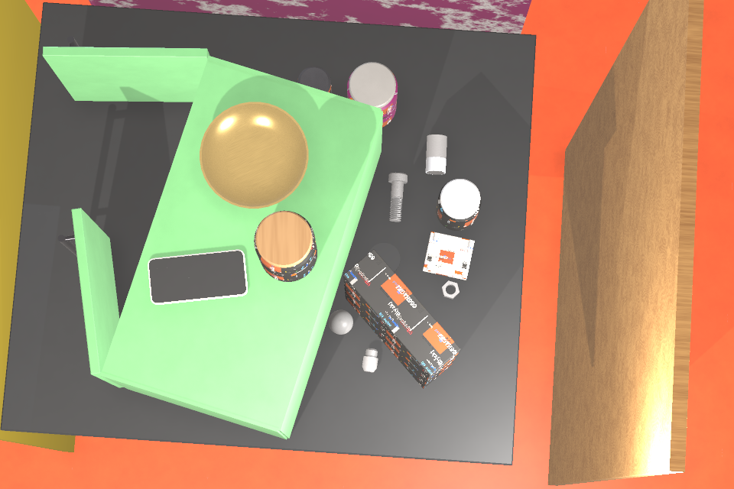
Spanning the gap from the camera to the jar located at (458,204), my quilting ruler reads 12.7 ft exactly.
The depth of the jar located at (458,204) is 12.7 ft.
